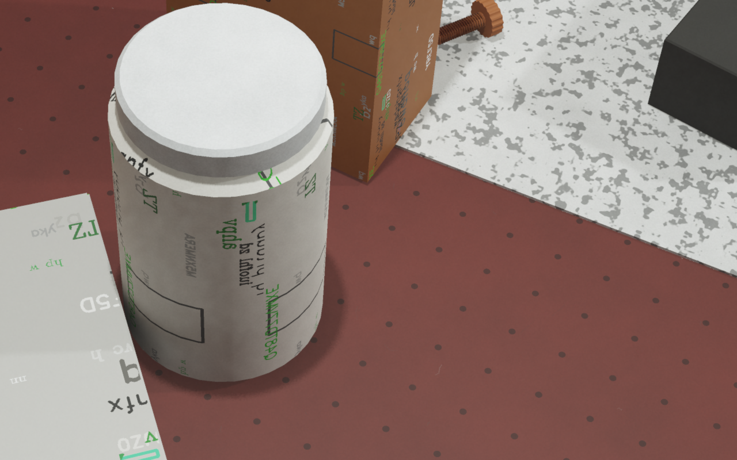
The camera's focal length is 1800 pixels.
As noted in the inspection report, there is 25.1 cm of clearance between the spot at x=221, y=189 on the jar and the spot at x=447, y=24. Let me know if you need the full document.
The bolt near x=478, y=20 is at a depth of 86.7 cm.
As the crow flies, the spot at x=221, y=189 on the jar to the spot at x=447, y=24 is 25.1 cm.
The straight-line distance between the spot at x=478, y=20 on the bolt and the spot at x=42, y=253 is 25.1 cm.
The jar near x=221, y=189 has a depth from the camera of 64.5 cm.
